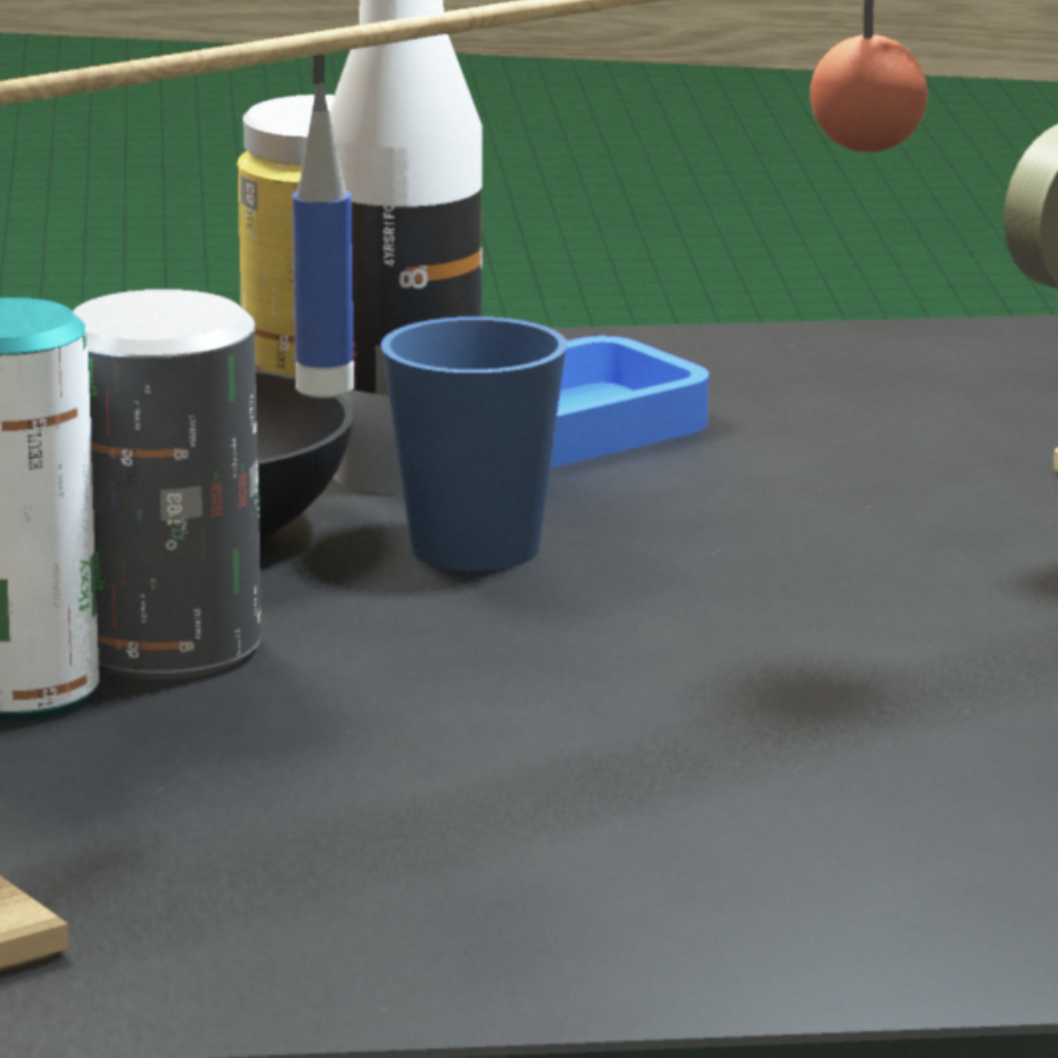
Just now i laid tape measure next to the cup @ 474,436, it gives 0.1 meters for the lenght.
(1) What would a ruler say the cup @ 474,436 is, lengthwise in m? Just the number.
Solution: 0.1
